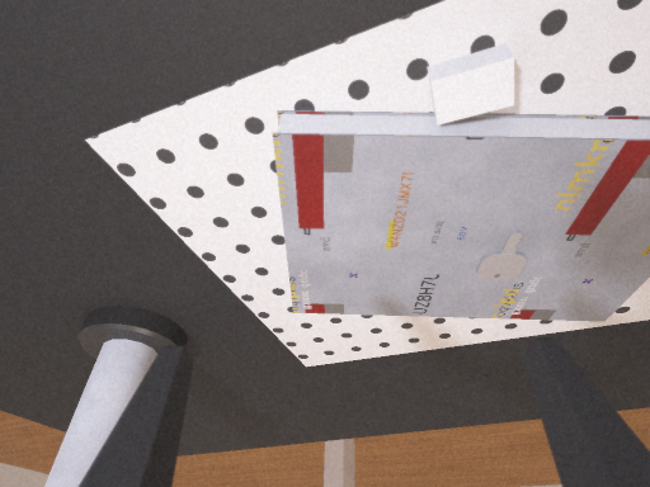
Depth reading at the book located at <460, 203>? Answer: 21.6 centimetres
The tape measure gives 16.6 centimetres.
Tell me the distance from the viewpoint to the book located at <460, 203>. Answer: 16.6 centimetres
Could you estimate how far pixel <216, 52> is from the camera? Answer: 13.9 centimetres
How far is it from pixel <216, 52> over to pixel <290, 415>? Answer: 36.8 centimetres
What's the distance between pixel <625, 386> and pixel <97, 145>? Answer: 41.1 centimetres
